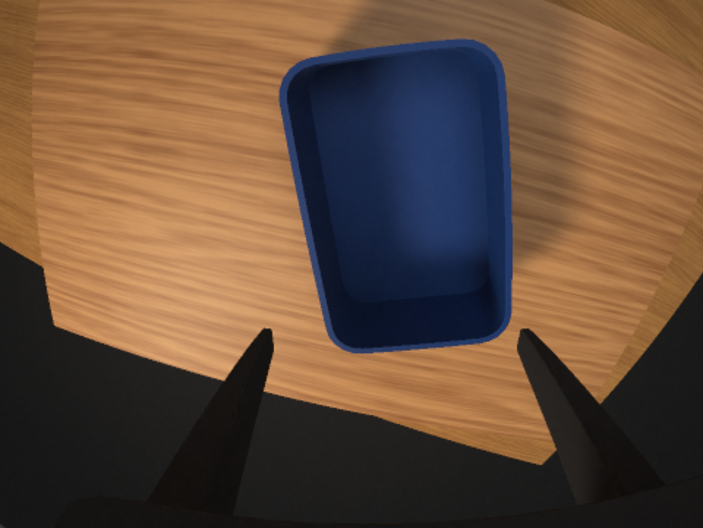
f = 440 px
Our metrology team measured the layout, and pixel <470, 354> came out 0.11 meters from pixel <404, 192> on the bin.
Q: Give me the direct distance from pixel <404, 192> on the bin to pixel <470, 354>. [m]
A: 0.11 meters
